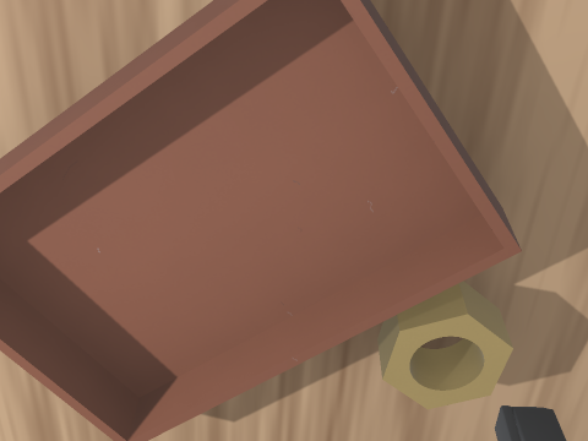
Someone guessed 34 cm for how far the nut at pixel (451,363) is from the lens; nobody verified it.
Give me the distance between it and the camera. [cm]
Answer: 20.5 cm.
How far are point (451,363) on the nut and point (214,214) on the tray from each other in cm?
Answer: 8.4 cm.
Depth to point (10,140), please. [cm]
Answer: 17.5 cm.
